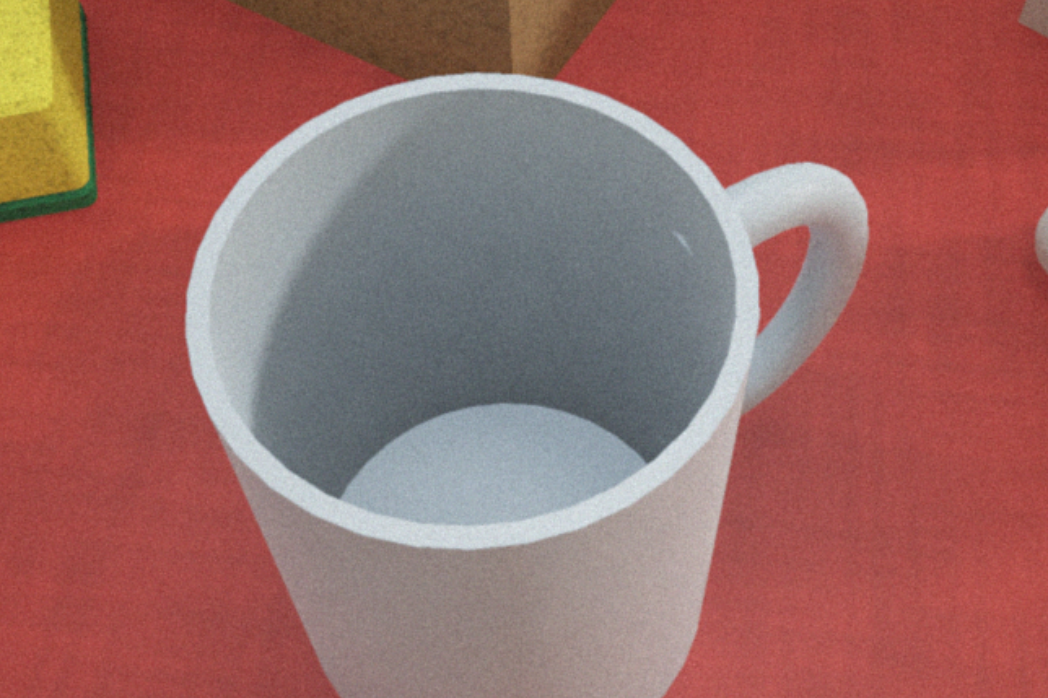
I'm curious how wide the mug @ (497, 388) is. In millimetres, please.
82

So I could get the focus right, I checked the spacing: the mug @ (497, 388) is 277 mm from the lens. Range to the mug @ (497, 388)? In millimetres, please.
277

